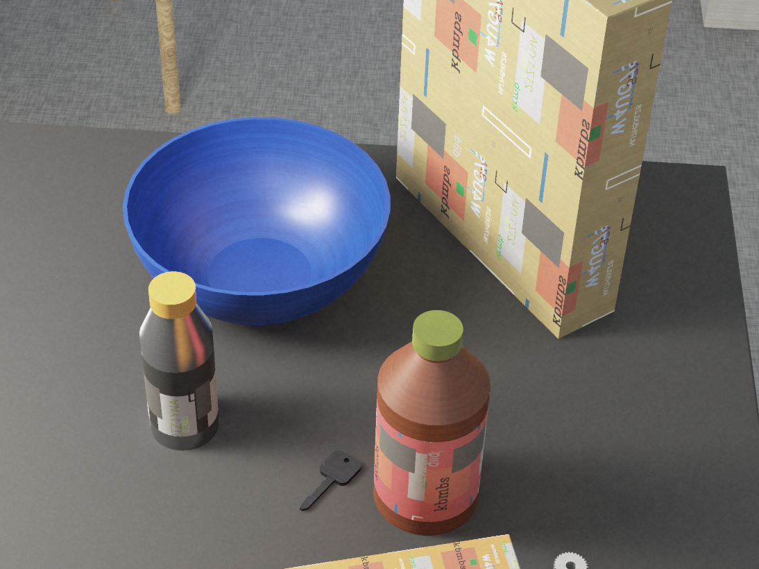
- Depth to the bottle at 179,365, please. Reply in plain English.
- Somewhere near 40 inches.
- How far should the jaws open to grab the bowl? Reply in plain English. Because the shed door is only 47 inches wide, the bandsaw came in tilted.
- I'd say 8 inches.
